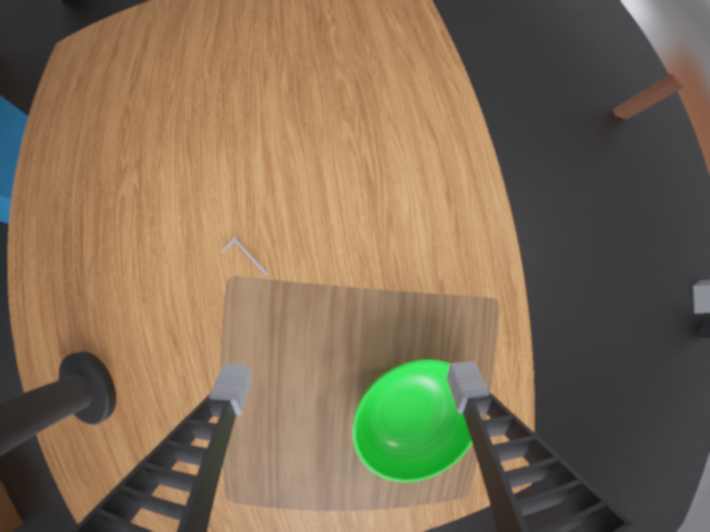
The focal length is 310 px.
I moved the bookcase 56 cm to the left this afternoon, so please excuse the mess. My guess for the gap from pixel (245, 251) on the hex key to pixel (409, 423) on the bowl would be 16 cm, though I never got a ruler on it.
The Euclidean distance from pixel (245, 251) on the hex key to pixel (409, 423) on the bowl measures 25.8 cm.
